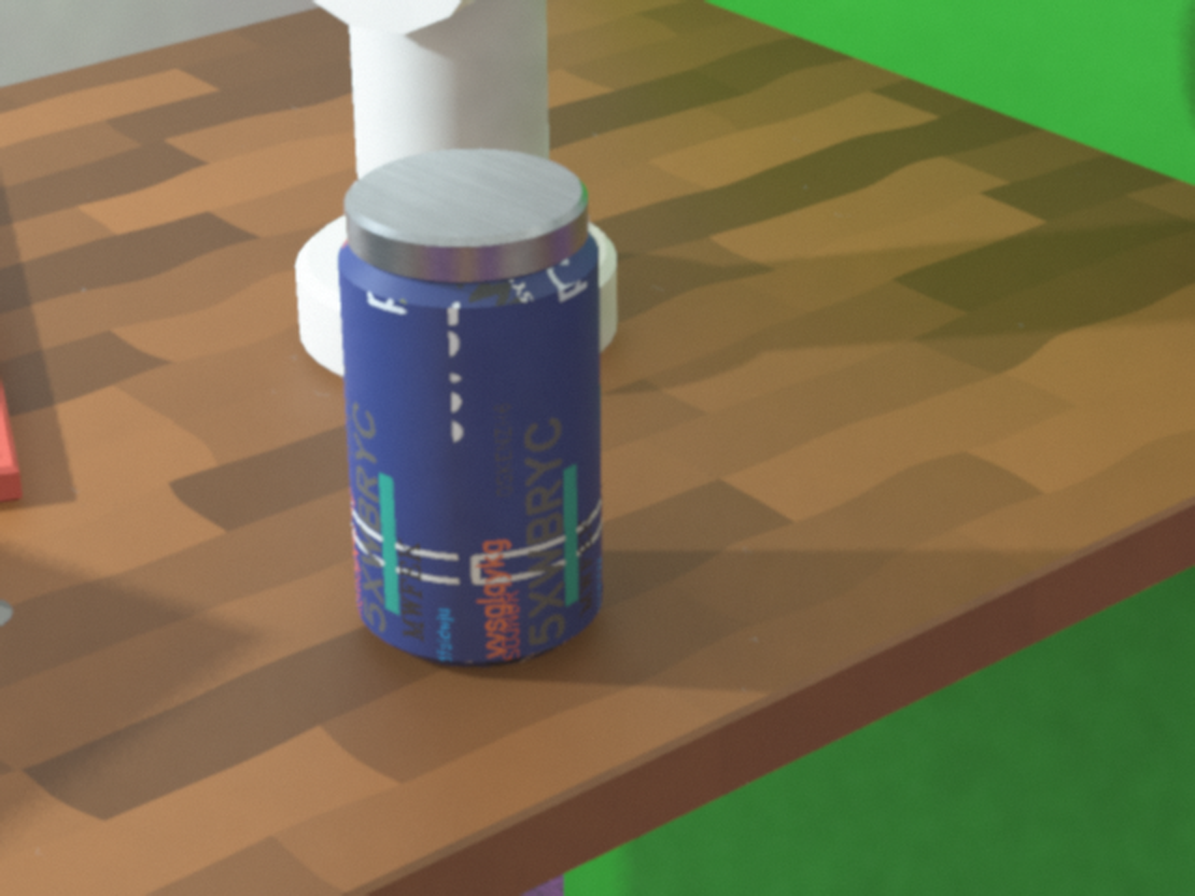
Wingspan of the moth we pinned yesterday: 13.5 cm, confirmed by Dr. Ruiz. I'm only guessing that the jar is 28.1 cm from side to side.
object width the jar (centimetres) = 7.8
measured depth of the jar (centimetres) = 80.7
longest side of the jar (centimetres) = 16
